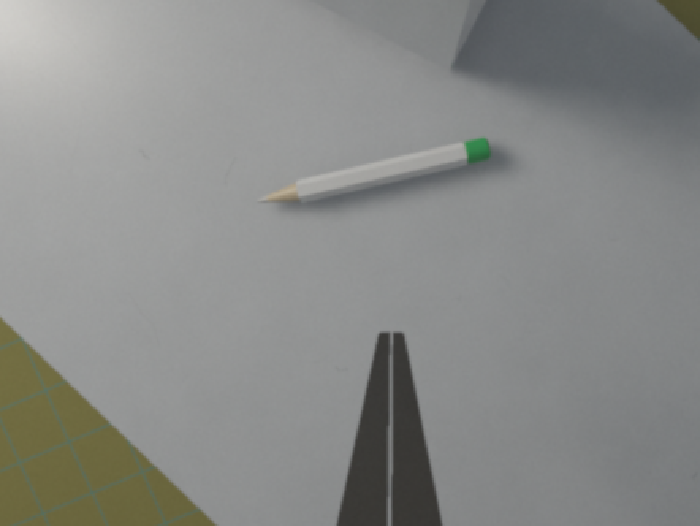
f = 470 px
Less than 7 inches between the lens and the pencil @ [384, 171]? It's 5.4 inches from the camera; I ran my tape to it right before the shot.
yes

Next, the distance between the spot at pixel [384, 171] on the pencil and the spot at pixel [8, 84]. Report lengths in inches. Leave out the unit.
4.8

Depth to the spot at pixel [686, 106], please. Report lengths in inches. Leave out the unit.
5.1

